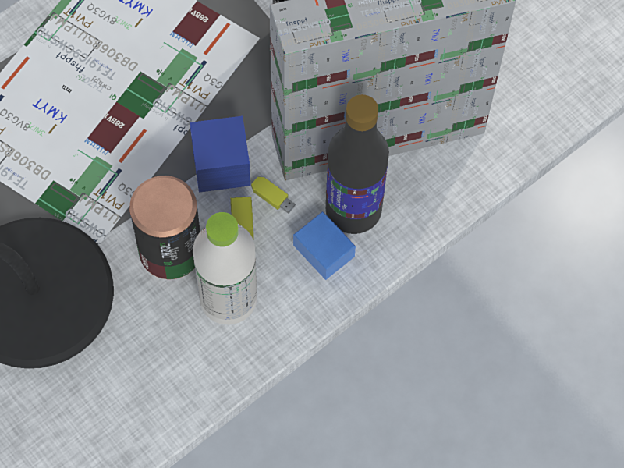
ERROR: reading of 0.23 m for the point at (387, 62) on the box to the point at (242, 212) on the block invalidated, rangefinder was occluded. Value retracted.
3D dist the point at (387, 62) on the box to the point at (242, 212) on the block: 0.25 m.
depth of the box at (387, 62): 1.66 m.
